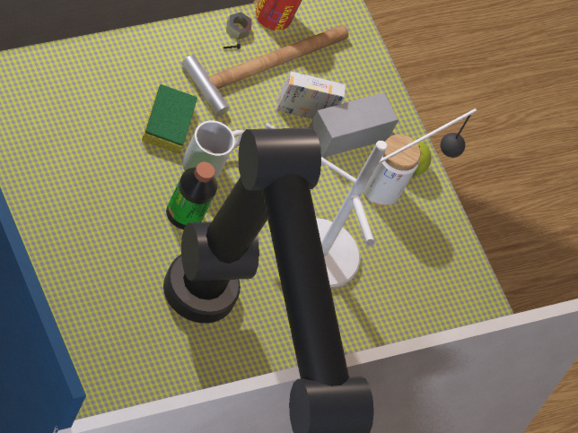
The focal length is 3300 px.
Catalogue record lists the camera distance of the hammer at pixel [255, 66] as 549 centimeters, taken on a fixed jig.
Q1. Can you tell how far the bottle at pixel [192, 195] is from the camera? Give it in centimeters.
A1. The camera is 523 centimeters from the bottle at pixel [192, 195].

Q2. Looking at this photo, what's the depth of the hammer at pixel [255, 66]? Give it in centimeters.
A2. Based on your figure, 549 centimeters.

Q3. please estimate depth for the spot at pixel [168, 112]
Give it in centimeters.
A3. The depth is 538 centimeters.

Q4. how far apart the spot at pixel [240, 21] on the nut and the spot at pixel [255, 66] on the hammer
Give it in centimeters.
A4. I get 10 centimeters.

